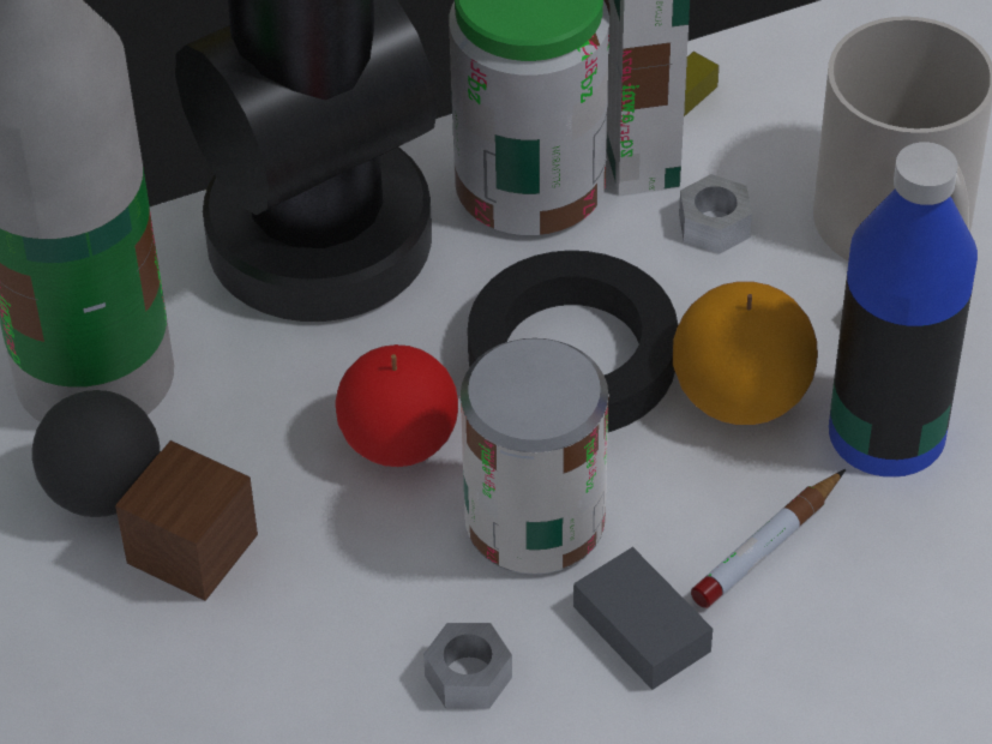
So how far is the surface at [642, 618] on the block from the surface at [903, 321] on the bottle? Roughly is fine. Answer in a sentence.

My estimate is 20 centimeters.

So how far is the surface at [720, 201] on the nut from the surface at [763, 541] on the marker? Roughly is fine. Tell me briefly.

Roughly 25 centimeters.

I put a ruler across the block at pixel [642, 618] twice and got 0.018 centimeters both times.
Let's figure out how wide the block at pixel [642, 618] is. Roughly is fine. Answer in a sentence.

I think there's been a mix-up: it looks like 4 centimeters, not 0.018 centimeters.

